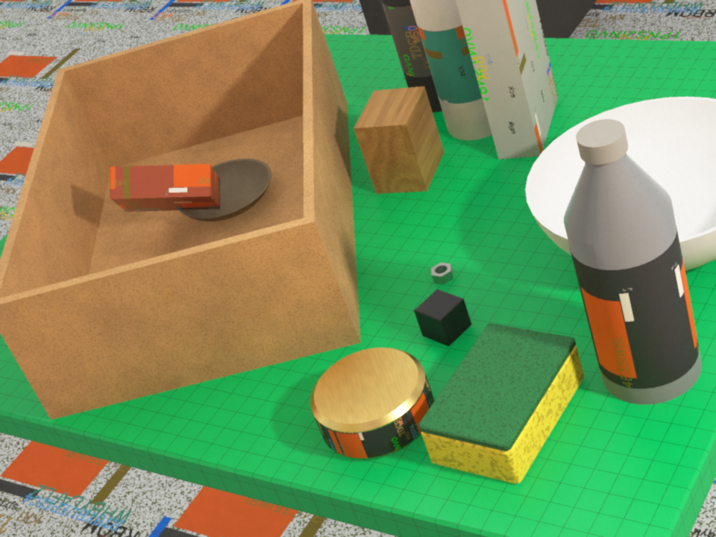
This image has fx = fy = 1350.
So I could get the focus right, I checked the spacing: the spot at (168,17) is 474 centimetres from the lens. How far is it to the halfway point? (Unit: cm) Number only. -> 237
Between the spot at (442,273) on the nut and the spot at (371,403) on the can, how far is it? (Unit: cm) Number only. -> 23
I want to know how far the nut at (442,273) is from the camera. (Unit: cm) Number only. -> 143
